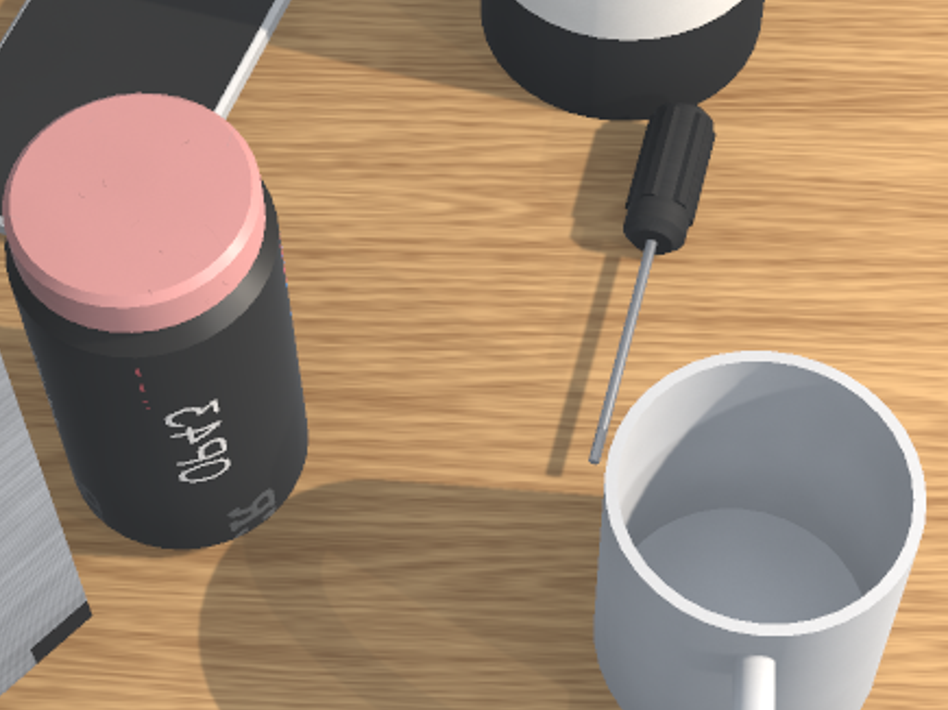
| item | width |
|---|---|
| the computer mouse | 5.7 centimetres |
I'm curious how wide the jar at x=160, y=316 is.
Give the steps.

Depth: about 58.1 cm
Endpoints: (36, 360), (286, 281)
Apparent size = sqrt((286 - 36)^2 + (360 - 281)^2) = 262 px
Focal length: about 2390 px
Physical size = depth * apparent size / focal length = 58.1 * 262 / 2390 = 6.4 cm
